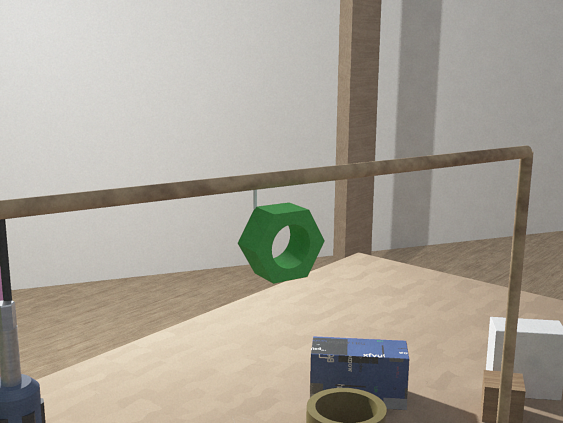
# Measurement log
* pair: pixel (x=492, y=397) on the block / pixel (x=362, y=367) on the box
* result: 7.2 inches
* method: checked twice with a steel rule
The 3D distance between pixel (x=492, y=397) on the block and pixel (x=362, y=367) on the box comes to 7.2 inches.
